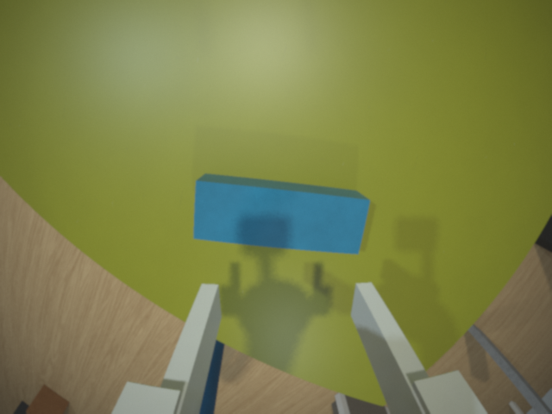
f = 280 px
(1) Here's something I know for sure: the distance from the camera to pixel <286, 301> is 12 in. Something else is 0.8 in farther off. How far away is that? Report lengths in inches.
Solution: 12.8
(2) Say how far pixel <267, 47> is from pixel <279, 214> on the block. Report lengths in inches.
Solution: 6.1
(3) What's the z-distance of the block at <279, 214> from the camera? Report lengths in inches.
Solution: 9.3
